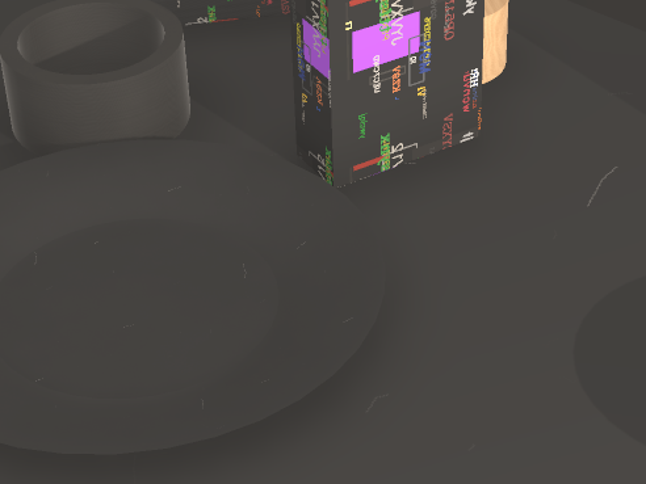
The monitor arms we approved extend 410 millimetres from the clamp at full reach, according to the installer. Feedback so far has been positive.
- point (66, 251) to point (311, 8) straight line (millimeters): 165
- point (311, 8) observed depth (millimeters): 798
